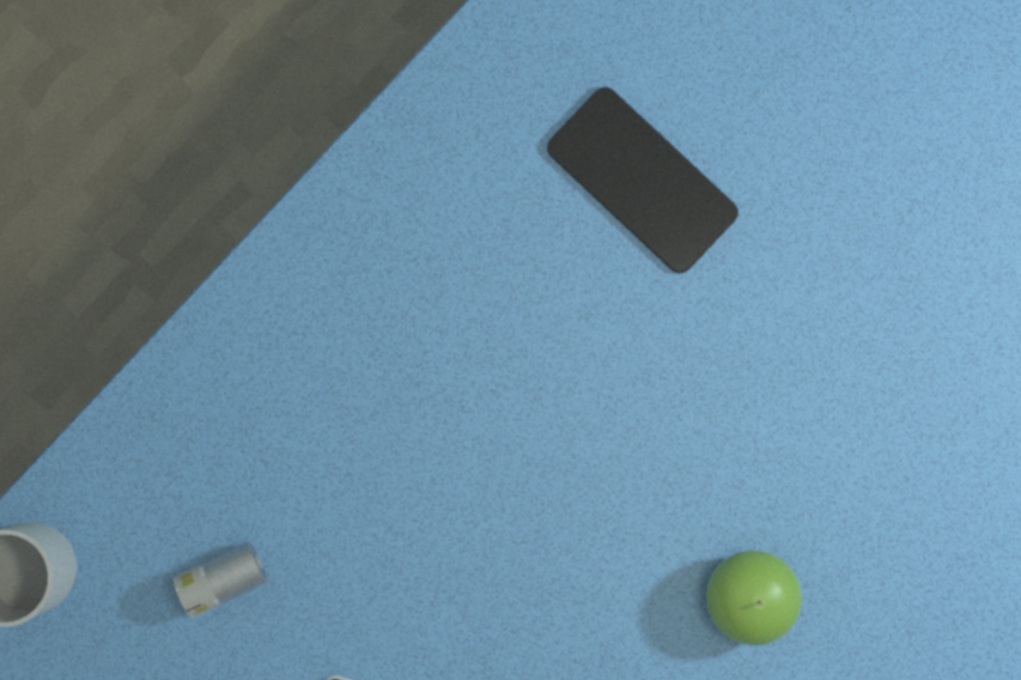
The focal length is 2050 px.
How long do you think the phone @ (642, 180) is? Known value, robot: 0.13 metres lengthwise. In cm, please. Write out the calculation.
True size ≈ 13.0 cm, as given
No estimate is needed, so the answer is 13.0 cm.
